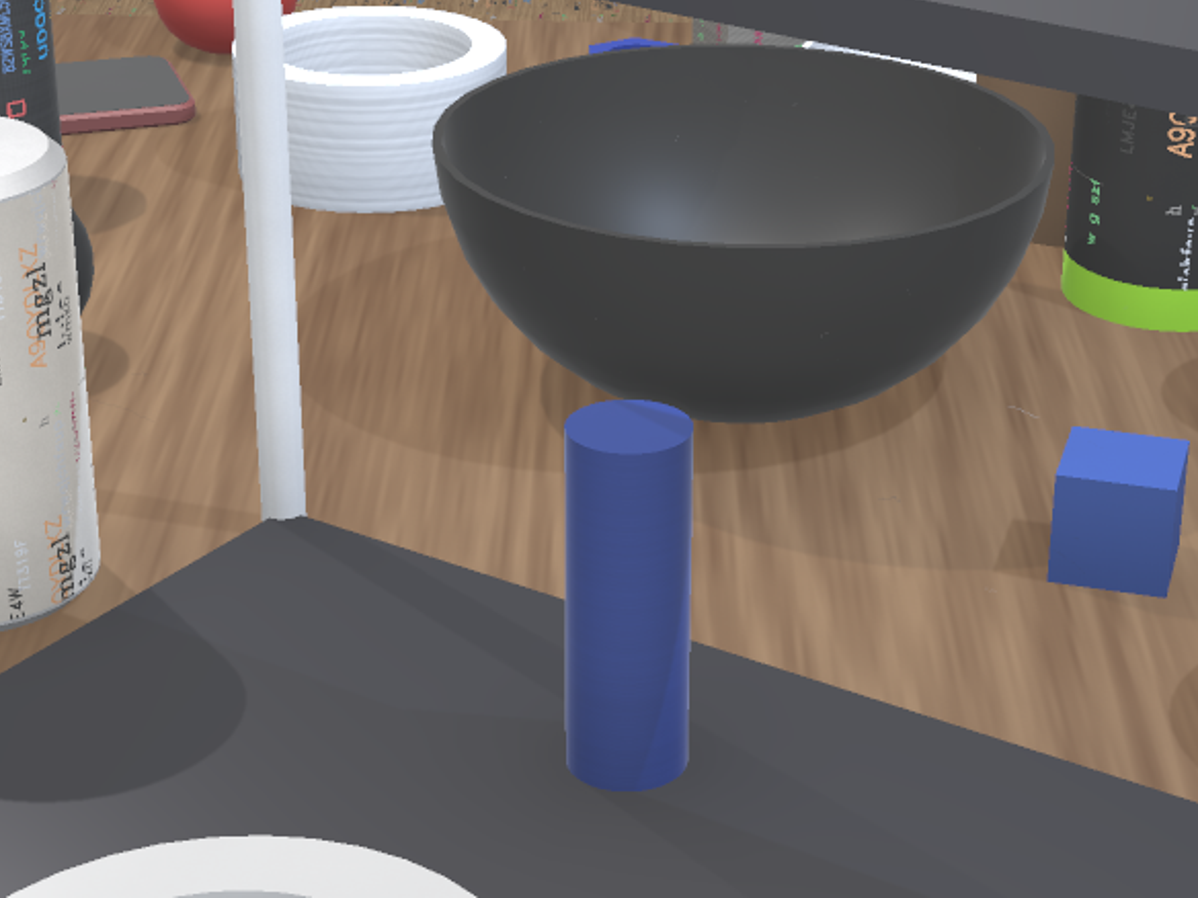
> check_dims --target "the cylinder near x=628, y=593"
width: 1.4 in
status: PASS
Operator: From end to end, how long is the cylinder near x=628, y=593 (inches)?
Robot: 4.5 in.
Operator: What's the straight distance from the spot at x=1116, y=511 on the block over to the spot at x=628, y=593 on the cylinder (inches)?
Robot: Straight line: 8.6 in.
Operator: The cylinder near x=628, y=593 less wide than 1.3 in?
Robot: no
